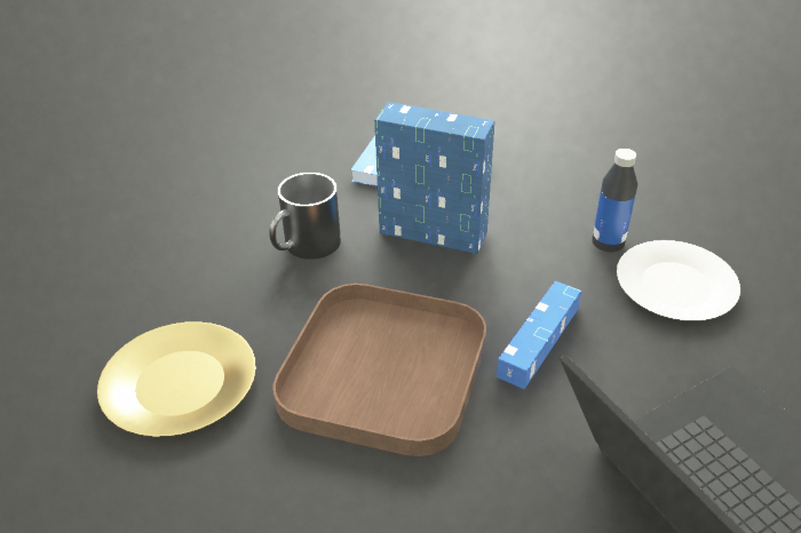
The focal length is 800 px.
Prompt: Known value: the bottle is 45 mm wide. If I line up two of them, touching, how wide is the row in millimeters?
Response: 90 mm

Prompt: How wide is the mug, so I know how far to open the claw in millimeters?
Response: 83 mm

